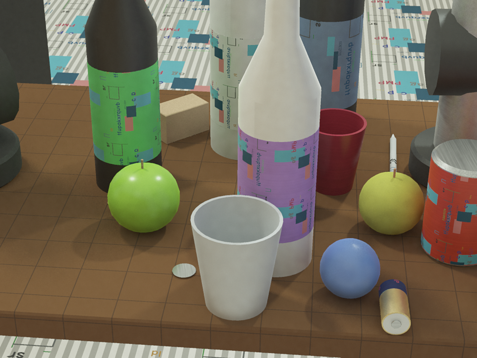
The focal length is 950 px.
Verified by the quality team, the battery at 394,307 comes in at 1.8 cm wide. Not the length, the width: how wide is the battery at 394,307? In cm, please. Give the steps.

Actual span ~ 1.8 cm, as given
There's nothing to calculate: the width is 1.8 cm.
